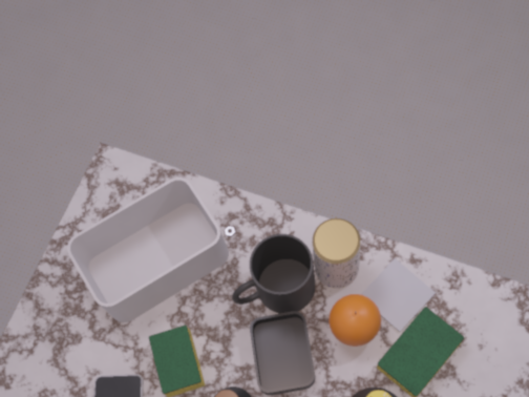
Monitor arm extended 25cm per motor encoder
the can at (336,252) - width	6.2cm
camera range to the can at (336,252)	106cm
